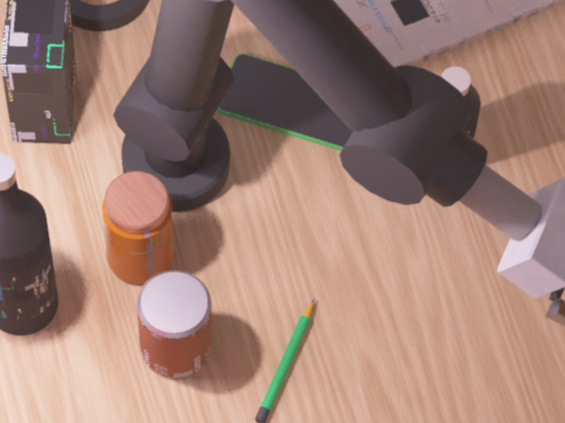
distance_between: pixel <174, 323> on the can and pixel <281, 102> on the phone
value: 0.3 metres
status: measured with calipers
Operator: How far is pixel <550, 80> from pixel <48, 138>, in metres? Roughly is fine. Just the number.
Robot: 0.5
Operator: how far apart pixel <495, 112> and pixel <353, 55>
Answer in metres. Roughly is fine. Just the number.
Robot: 0.4
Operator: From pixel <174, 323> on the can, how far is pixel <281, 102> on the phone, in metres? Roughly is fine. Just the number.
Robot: 0.3
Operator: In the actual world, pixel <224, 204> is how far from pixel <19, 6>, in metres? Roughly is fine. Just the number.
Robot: 0.3
